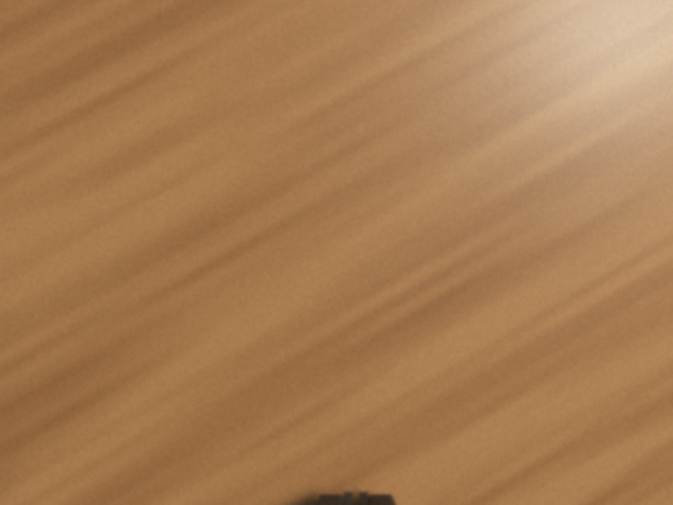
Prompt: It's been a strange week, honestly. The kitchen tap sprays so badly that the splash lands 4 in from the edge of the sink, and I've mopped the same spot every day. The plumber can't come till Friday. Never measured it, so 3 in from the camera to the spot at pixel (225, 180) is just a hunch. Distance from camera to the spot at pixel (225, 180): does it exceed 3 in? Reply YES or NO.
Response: YES

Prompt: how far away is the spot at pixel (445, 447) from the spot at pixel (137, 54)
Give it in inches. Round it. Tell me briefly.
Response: Roughly 3 in in a straight line.

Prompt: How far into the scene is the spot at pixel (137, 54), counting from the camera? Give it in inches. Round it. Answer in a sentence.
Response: It's 4 in away.

